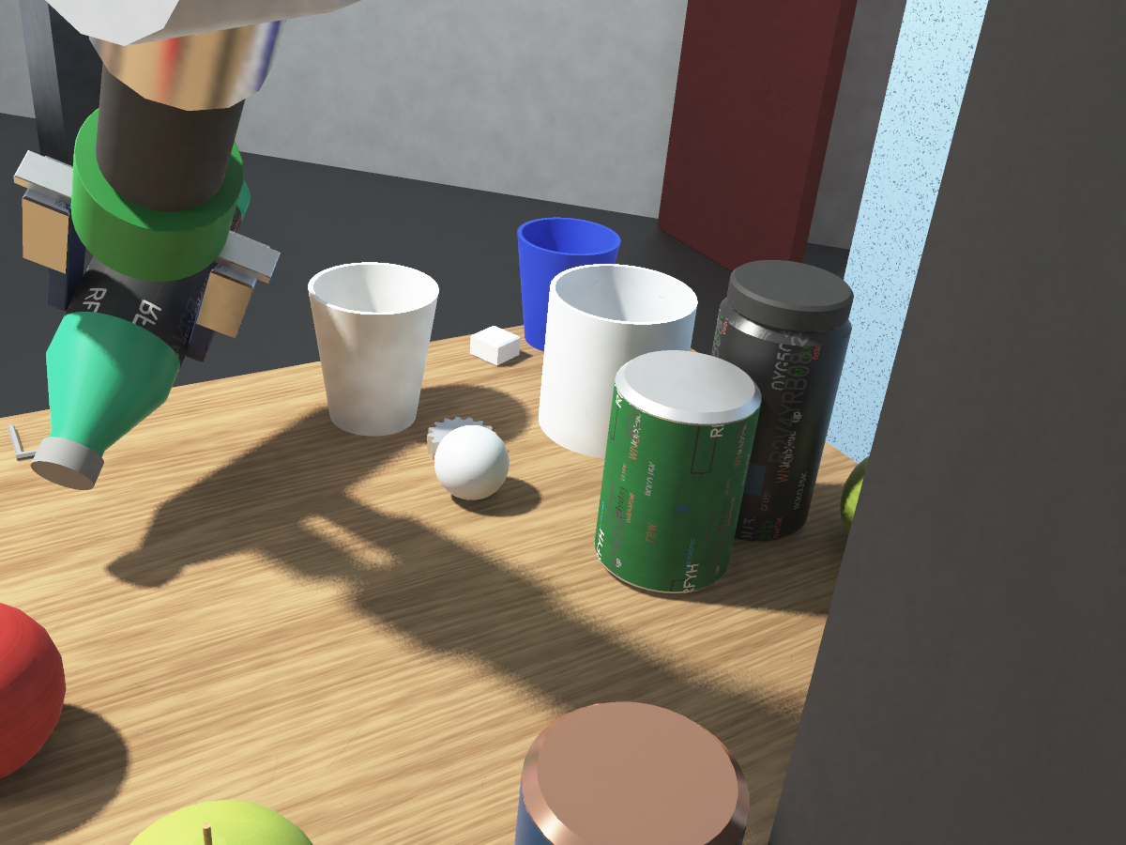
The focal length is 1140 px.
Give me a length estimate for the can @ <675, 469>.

Approximately 12.5 centimetres.

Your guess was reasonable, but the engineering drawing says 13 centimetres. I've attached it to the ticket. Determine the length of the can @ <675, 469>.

13 centimetres.

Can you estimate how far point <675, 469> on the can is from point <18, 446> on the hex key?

Approximately 39.7 centimetres.

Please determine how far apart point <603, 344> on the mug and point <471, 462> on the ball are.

Approximately 11.3 centimetres.

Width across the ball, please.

Approximately 4.3 centimetres.

